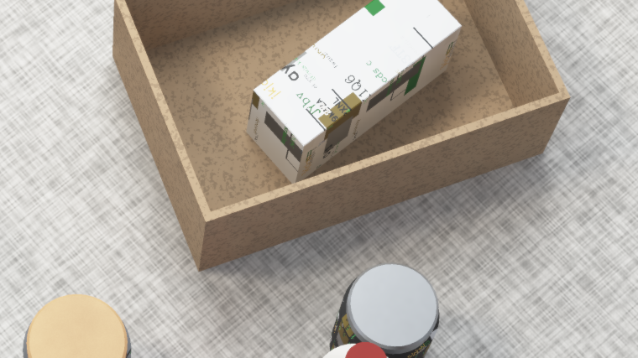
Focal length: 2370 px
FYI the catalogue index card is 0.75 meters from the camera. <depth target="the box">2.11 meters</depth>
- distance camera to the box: 2.11 meters.
